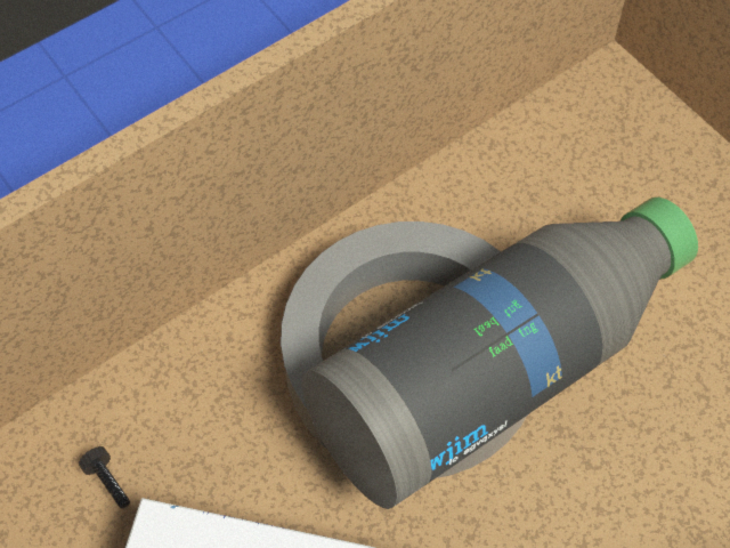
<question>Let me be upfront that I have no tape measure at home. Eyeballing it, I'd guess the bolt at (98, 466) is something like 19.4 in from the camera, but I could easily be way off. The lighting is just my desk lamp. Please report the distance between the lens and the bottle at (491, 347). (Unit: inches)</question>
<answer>16 in</answer>
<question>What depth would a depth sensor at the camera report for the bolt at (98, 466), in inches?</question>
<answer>18.3 in</answer>
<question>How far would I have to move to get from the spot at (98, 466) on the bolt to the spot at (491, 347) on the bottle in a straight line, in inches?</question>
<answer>6.6 in</answer>
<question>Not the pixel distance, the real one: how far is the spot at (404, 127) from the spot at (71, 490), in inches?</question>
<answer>8 in</answer>
